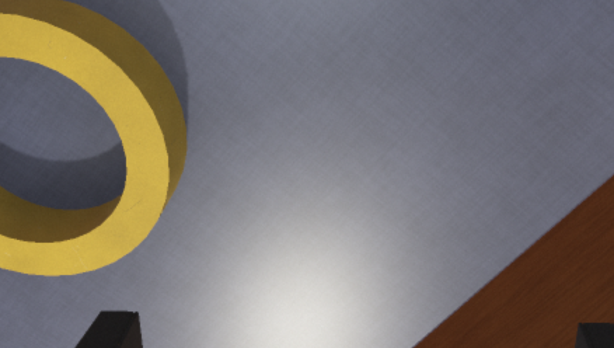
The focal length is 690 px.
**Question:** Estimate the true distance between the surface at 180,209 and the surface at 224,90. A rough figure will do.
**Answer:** Approximately 6 centimetres

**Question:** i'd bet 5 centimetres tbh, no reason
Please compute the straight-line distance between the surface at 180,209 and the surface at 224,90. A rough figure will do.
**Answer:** Approximately 6 centimetres

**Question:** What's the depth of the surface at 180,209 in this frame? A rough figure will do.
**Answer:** Approximately 30 centimetres

